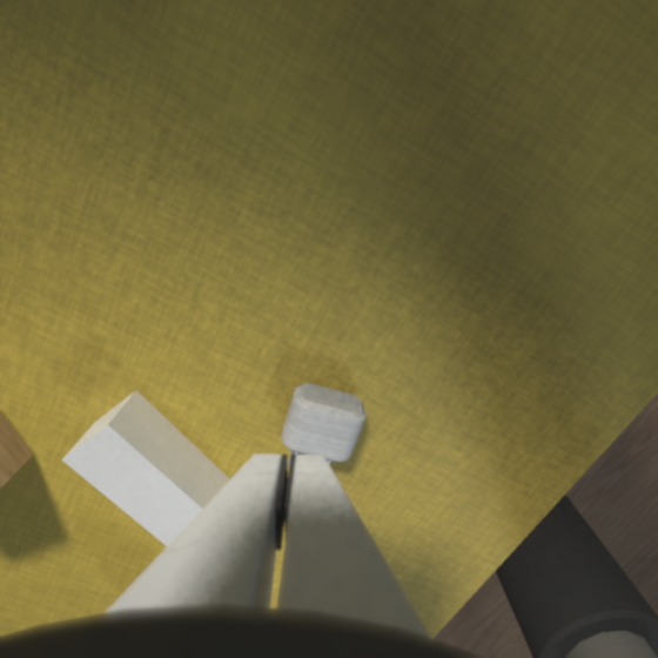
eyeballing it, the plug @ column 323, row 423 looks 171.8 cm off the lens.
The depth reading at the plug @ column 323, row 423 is 21.3 cm.
